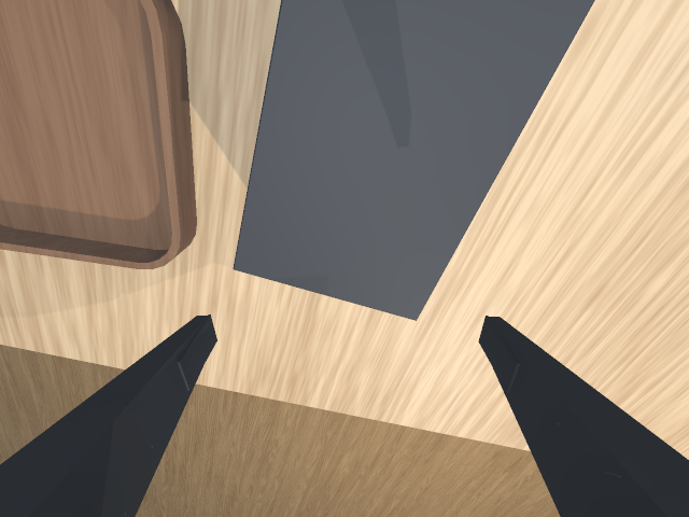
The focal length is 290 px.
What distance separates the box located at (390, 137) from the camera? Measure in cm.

13.2 centimetres

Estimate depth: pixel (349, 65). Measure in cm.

12 centimetres

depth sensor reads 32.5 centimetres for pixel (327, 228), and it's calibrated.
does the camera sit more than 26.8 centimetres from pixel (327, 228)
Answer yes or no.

yes

